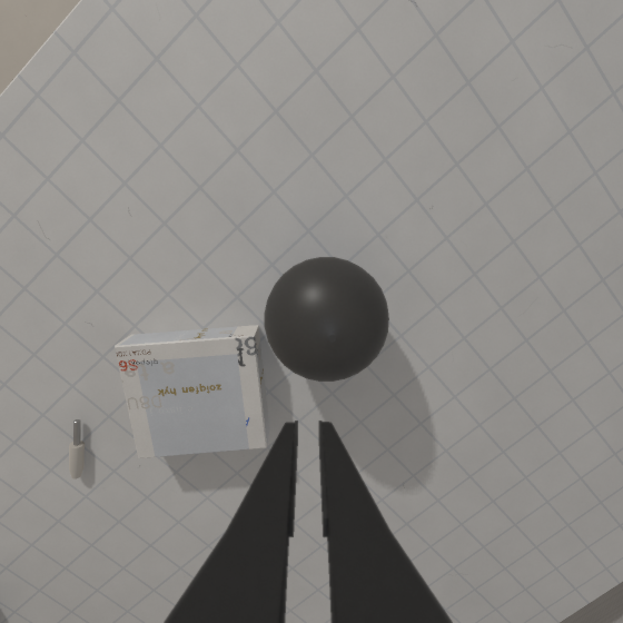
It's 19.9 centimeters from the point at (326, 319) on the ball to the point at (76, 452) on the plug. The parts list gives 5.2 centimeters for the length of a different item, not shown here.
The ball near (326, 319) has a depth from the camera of 15.7 centimeters.
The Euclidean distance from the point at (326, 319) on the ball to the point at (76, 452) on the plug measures 19.9 centimeters.
